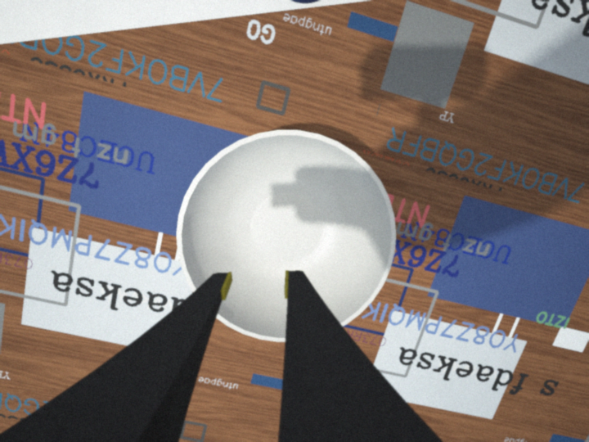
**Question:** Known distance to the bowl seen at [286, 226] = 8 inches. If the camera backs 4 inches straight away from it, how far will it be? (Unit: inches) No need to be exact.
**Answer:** 12

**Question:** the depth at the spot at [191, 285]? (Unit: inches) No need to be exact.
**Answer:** 7

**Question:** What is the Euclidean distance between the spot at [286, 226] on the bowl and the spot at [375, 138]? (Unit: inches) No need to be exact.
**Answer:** 3

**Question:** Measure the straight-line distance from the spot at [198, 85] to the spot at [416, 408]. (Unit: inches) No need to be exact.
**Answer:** 11

